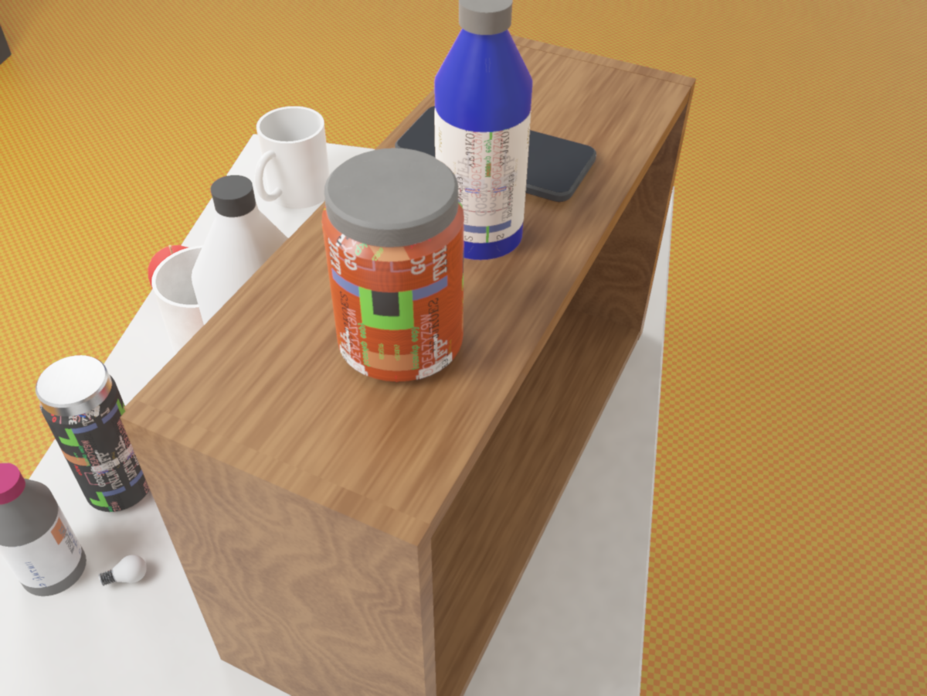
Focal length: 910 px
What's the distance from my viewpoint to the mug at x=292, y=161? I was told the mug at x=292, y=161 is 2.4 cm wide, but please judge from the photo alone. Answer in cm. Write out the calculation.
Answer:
Physical size ≈ 8.5 cm
Edges: (260, 157), (327, 157)
Size in the image = 327 - 260 = 67 px
Distance = focal length × physical size / size in the image = 910 × 8.5 / 67 = 115.4 cm
